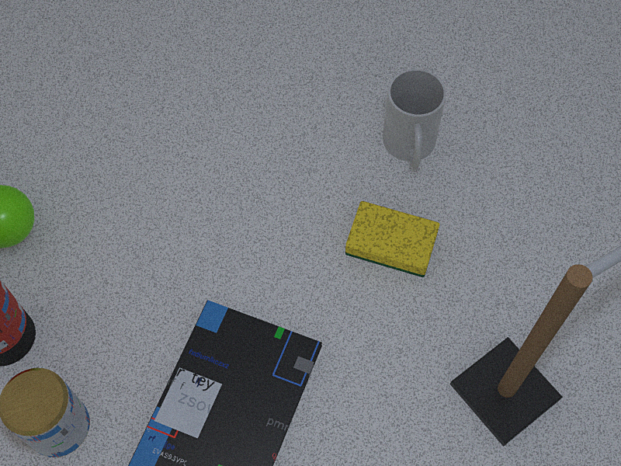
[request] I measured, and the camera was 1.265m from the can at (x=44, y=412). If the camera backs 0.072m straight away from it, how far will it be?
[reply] 1.337m
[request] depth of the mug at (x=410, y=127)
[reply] 1.516m
